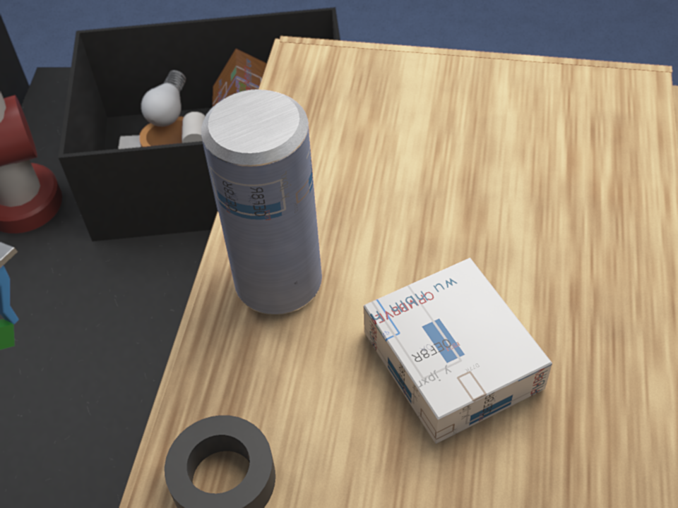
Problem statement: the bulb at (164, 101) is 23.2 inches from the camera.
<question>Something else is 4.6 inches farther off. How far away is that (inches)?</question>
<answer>That comes to 27.8 inches.</answer>
